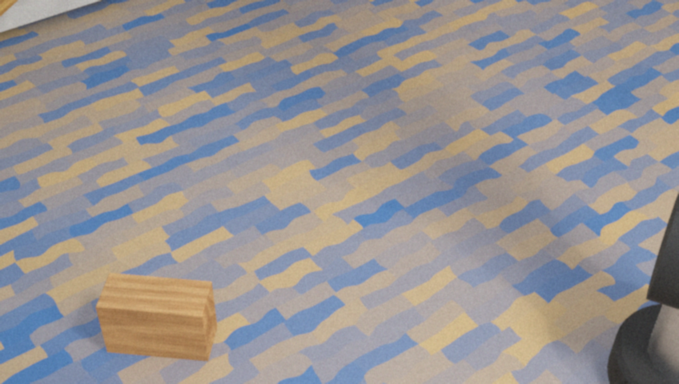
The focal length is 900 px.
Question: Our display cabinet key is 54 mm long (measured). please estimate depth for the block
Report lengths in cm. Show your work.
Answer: Actual size ≈ 9.2 cm
Endpoints: (97, 311), (216, 322)
Size in the image = √((216 − 97)² + (322 − 311)²) = 120 px
Distance = focal length × actual size / size in the image = 900 × 9.2 / 120 = 69.0 cm
